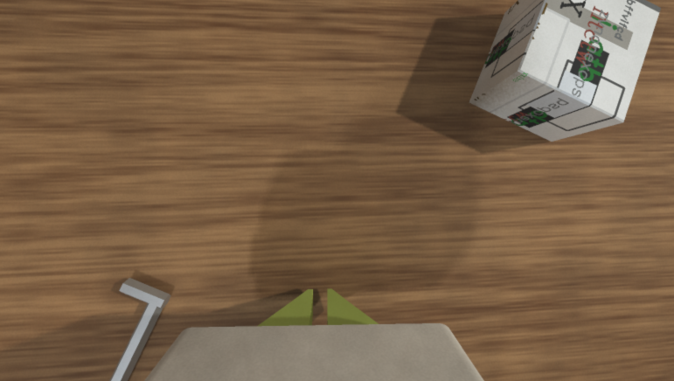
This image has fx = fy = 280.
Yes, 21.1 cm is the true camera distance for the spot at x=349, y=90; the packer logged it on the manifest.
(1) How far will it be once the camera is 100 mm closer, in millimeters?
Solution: Going by the figure you gave, it's 111 mm.
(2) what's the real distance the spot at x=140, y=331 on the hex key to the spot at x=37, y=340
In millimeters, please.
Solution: 70 mm
